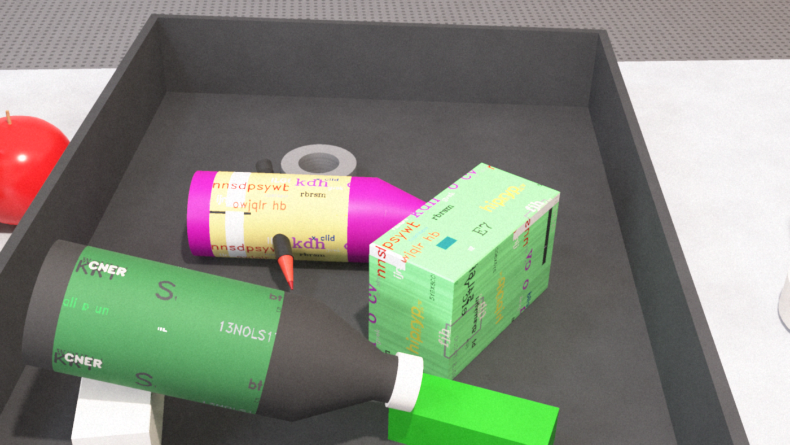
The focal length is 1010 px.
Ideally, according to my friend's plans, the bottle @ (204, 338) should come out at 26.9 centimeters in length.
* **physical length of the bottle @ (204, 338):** 20.1 centimeters
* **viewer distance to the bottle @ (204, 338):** 49.9 centimeters
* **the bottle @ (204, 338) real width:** 6.4 centimeters
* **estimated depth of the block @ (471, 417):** 54.6 centimeters
